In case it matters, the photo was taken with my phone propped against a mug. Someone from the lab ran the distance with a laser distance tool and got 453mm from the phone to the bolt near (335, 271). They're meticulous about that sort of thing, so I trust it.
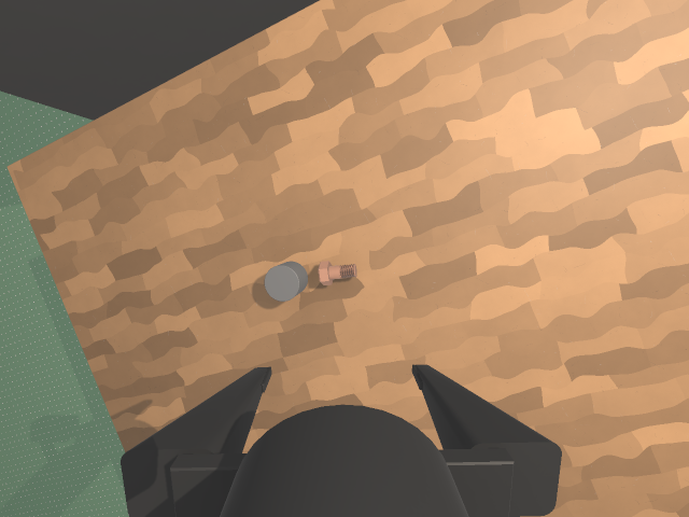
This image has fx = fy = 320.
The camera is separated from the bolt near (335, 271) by 453mm.
